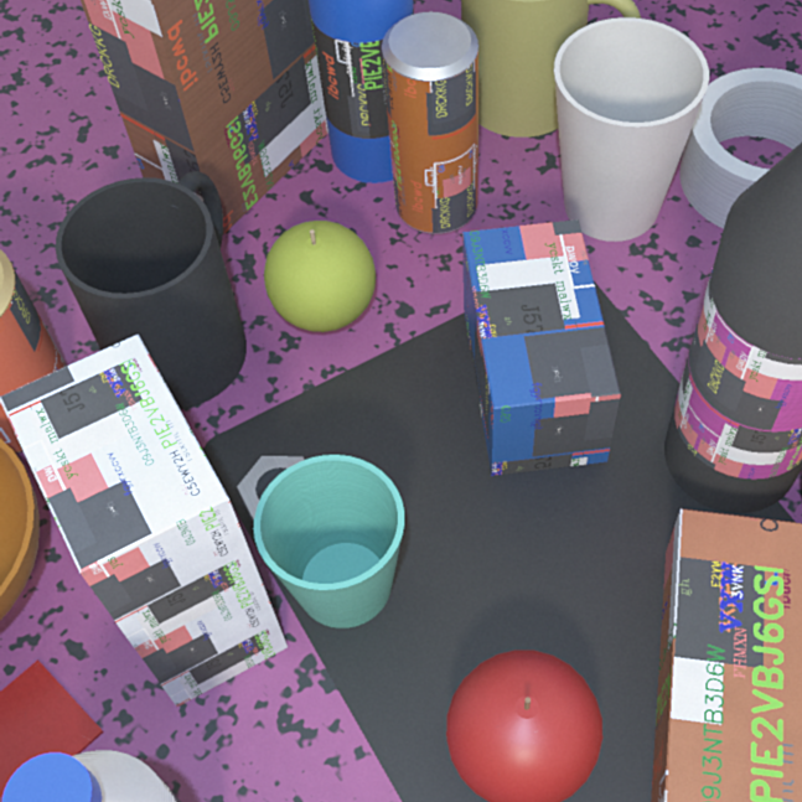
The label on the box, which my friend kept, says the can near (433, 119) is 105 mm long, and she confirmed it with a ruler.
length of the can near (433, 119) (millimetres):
105
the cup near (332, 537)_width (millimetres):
54
